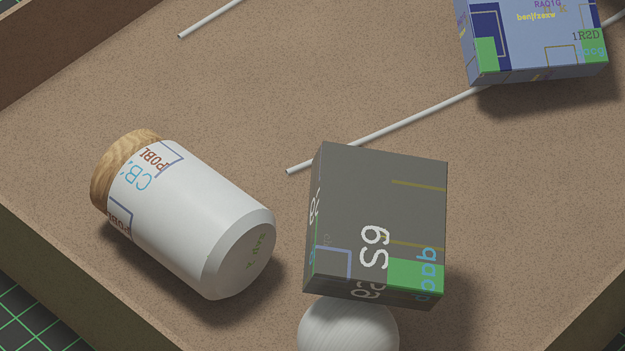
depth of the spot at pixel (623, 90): 40.1 inches
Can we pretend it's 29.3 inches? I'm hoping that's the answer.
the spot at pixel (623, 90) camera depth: 40.1 inches
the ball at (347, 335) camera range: 32.4 inches
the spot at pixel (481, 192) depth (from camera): 37.8 inches
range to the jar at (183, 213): 34.2 inches
